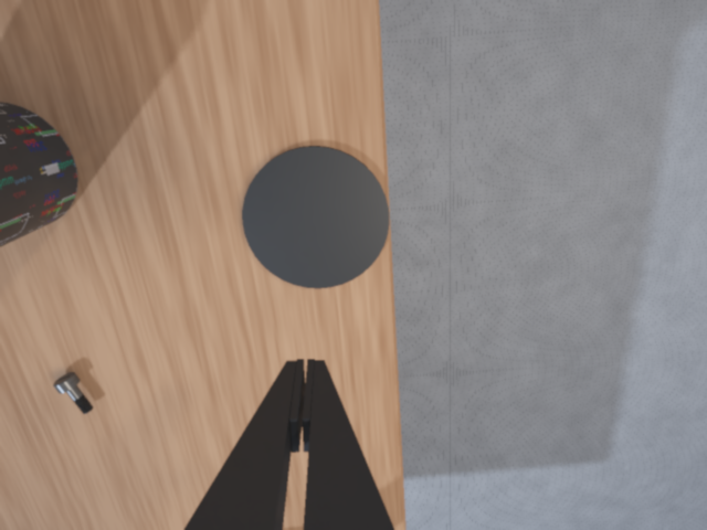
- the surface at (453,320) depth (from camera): 103.5 cm
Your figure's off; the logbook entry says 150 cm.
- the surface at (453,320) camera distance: 150 cm
